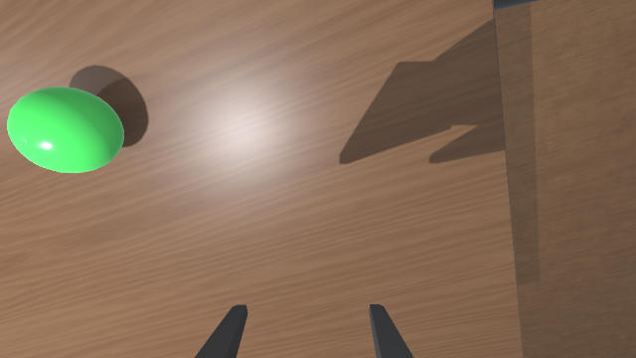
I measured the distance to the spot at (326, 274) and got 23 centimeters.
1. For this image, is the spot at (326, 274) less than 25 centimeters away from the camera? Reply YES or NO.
YES
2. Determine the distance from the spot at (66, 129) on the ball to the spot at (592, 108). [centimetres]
~130 centimeters
